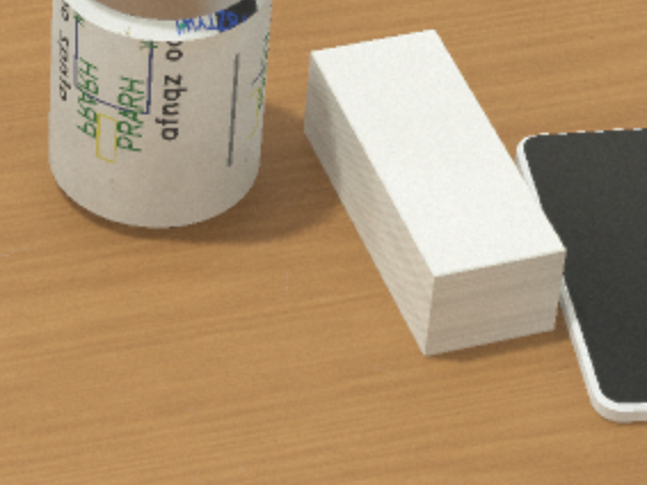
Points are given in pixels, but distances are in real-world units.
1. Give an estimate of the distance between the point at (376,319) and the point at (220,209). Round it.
7 cm
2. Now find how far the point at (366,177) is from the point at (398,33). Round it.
12 cm
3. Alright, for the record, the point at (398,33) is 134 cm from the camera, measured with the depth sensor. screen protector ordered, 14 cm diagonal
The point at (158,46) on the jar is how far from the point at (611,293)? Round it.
18 cm
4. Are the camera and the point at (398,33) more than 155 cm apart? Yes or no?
no
